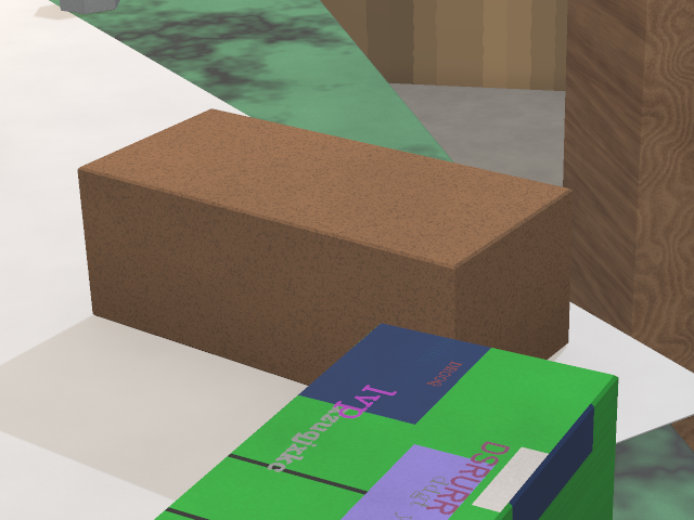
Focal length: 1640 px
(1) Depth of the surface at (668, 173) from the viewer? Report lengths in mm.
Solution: 1839
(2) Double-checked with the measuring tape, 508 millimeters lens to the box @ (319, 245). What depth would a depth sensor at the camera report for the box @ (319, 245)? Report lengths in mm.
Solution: 508
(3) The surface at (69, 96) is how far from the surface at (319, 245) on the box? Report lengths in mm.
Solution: 335
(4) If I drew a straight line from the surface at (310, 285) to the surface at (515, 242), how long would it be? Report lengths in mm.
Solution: 66
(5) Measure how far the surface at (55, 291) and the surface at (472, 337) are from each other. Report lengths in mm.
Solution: 181
